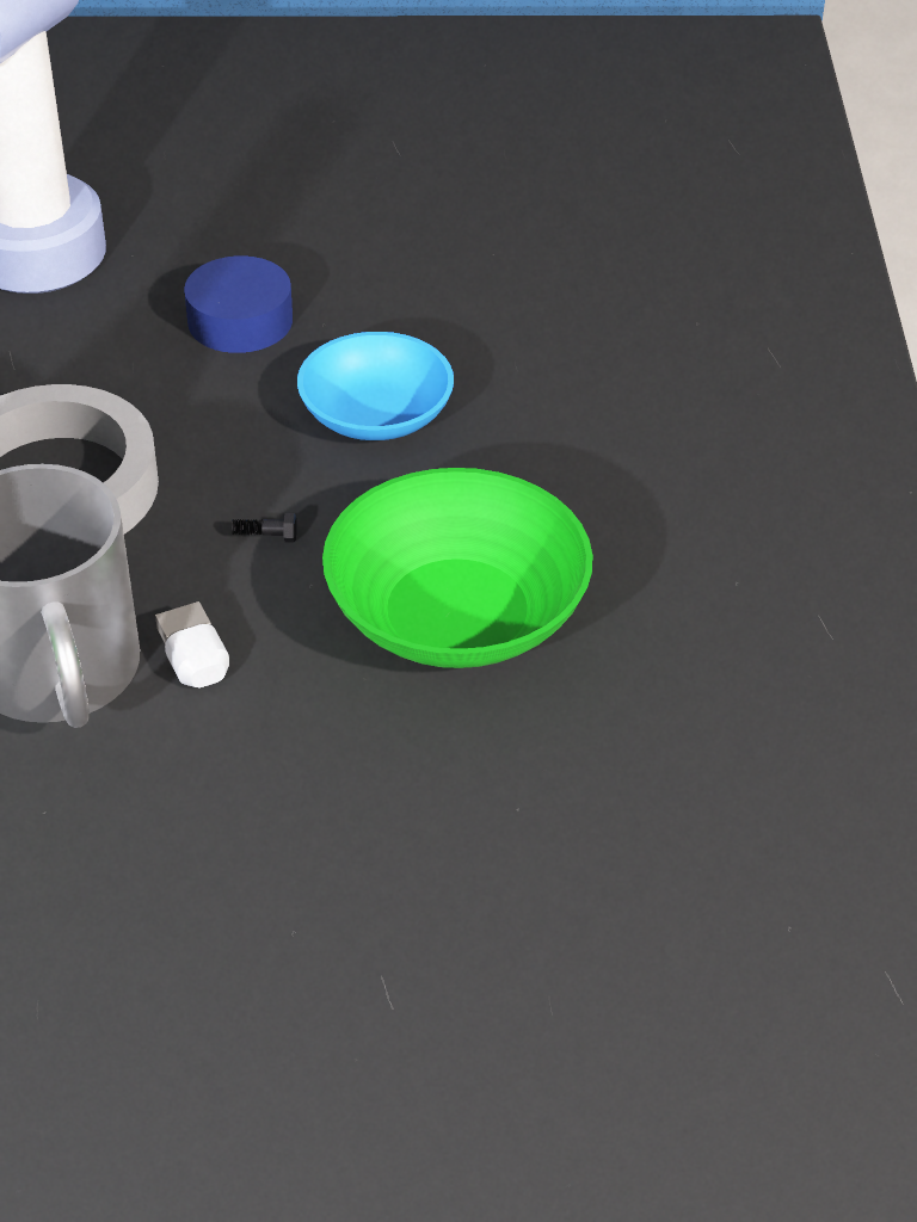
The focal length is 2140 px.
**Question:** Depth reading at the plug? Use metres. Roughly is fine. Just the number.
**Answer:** 0.96

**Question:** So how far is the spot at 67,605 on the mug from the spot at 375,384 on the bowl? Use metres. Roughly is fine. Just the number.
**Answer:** 0.27

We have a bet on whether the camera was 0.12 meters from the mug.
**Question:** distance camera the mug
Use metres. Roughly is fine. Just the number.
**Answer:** 0.91

